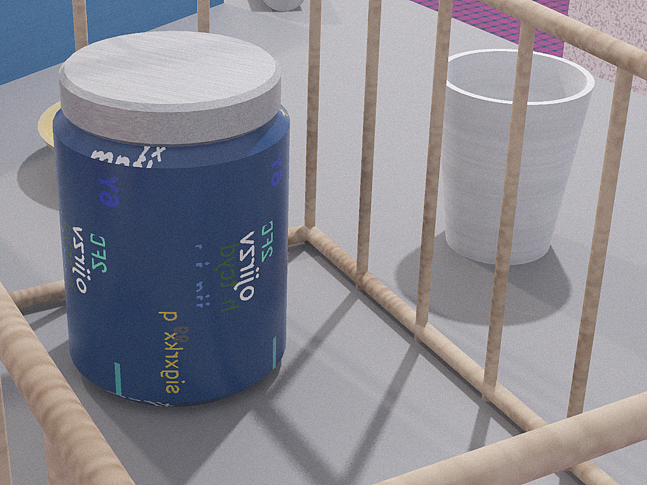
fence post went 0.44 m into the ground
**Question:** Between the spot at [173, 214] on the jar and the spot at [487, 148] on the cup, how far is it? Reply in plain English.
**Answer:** A string stretched from the spot at [487, 148] on the cup to the spot at [173, 214] on the jar would measure 0.165 m.

